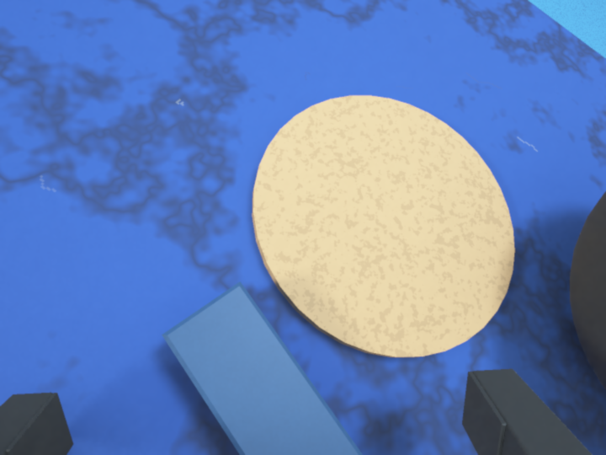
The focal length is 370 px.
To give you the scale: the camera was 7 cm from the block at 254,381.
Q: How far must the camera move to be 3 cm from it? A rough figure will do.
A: 4 cm
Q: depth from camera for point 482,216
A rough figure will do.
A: approximately 11 cm
